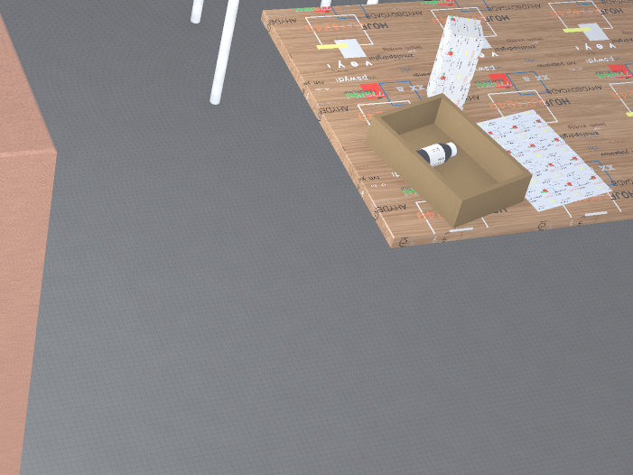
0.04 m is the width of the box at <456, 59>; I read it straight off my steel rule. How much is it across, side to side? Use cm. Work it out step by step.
Real size = 4.0 cm (your figure)
No estimate is needed, so the answer is 4.0 cm.
